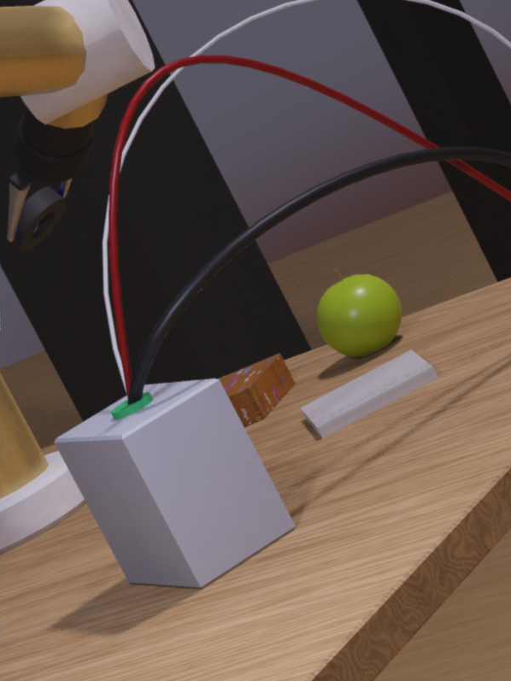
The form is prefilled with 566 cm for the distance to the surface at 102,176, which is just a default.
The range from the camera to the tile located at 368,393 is 208 cm.
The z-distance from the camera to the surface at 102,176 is 484 cm.
